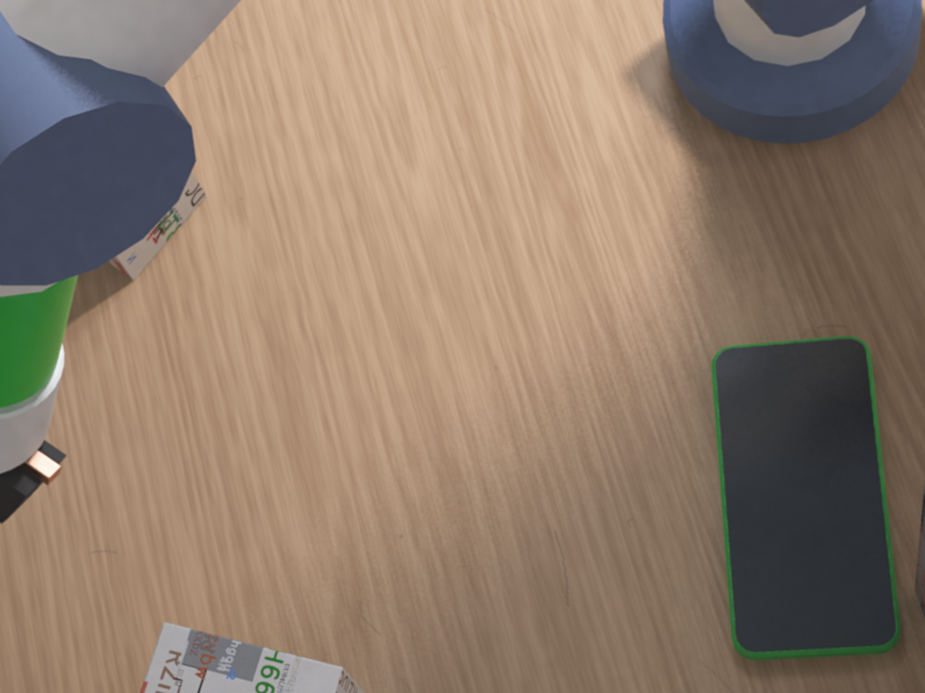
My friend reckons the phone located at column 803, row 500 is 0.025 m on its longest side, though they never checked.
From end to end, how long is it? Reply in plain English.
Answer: The span of the phone located at column 803, row 500 along its longest direction is 0.151 m.
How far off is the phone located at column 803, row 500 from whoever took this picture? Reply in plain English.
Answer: The camera sees the phone located at column 803, row 500 at a depth of 0.949 m.
